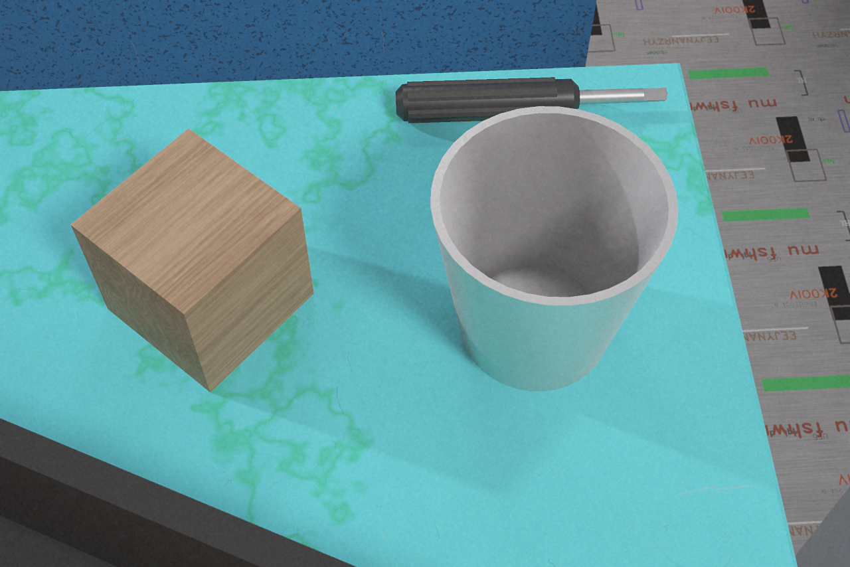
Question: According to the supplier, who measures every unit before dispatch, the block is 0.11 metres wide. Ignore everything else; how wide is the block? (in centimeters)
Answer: 11 cm

